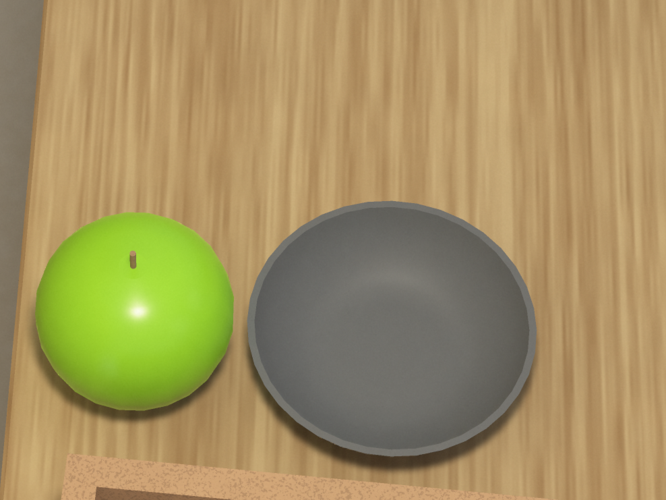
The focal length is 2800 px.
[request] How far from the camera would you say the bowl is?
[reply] 117 centimetres
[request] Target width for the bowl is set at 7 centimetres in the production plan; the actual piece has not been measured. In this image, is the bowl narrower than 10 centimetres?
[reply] No
